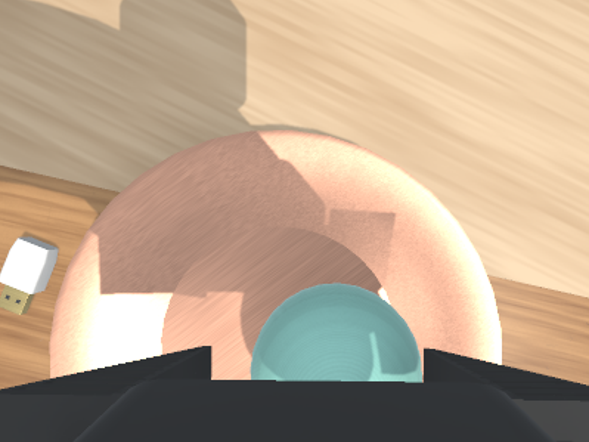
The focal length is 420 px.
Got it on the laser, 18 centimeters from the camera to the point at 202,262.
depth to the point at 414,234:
16.6 centimeters
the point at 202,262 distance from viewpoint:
18 centimeters
